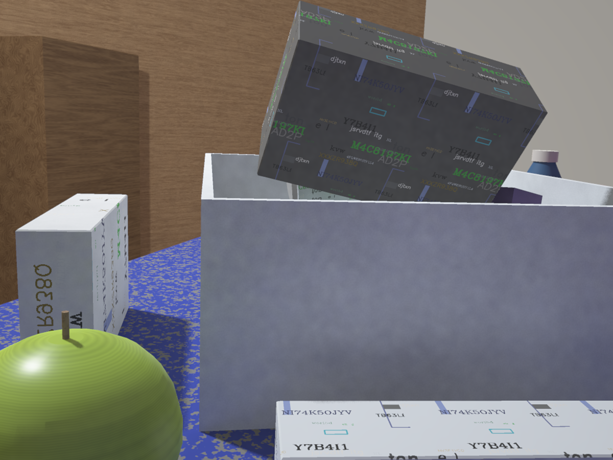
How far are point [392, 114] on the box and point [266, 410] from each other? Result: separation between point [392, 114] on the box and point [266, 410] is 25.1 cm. 25.1 cm
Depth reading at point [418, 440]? approx. 29.3 cm
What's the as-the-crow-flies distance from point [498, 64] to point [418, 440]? approx. 37.1 cm
